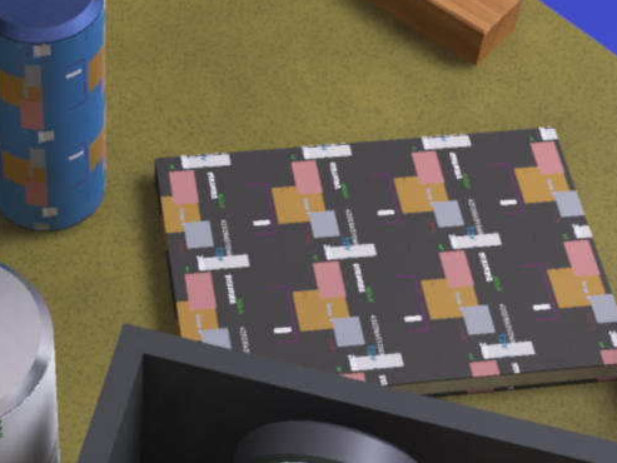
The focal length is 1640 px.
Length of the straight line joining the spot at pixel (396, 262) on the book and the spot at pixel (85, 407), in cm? About 15 cm
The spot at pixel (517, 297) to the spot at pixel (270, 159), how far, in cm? About 13 cm
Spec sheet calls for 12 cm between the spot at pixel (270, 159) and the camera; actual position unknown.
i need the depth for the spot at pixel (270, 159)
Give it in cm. About 76 cm
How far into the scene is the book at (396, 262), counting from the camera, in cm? About 73 cm
